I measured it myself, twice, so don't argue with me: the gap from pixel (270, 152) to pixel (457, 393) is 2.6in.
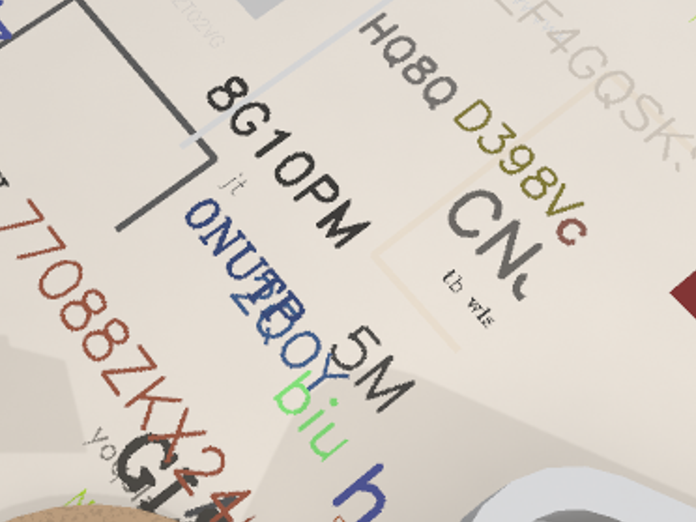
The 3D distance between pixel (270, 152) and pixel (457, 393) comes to 2.6in.
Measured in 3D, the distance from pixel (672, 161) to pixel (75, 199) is 5in.
